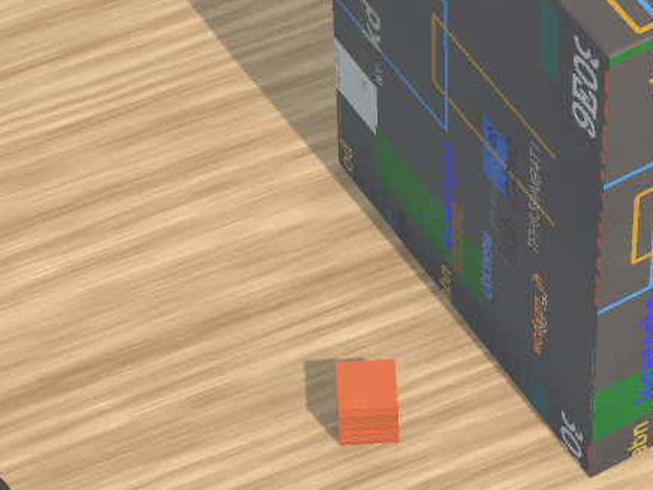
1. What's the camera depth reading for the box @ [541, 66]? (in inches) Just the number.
45
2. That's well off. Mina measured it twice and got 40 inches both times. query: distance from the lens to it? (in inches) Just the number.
40
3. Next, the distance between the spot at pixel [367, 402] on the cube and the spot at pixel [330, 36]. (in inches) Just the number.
6.8
